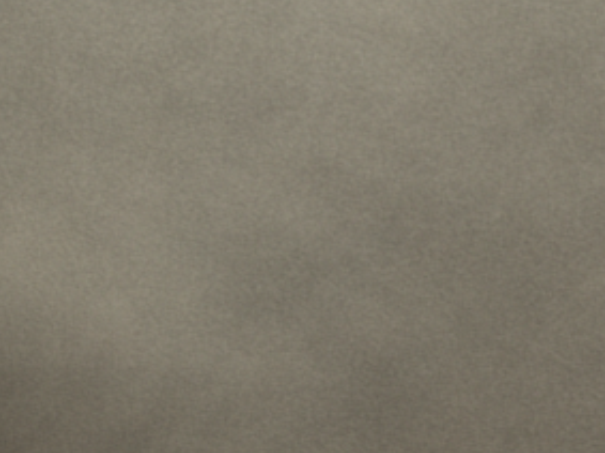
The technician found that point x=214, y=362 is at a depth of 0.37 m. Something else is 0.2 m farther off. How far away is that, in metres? 0.57 m
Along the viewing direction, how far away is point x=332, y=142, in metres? ~0.338 m
